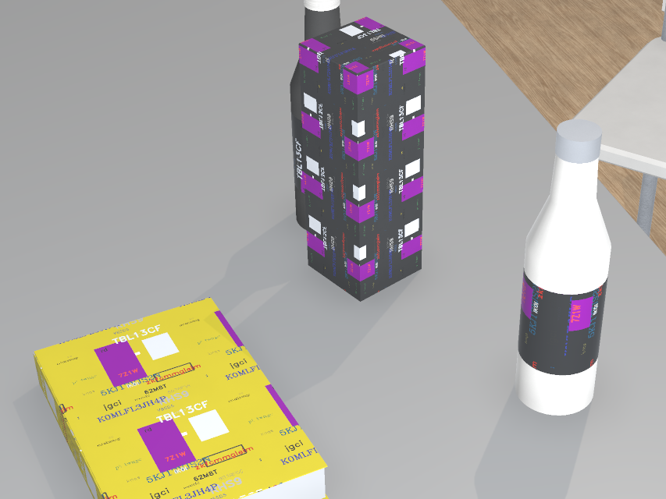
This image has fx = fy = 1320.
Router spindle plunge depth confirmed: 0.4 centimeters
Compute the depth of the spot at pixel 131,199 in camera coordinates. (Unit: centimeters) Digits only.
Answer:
125.6
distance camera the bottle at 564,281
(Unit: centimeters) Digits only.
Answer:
92.6
